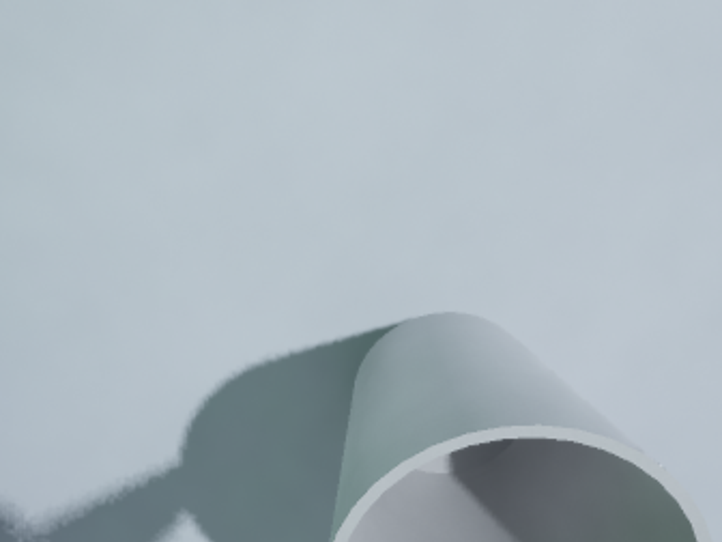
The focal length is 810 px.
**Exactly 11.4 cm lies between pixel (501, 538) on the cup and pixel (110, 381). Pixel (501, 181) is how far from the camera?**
21.4 cm

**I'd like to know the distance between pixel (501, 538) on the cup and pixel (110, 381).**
11.4 cm

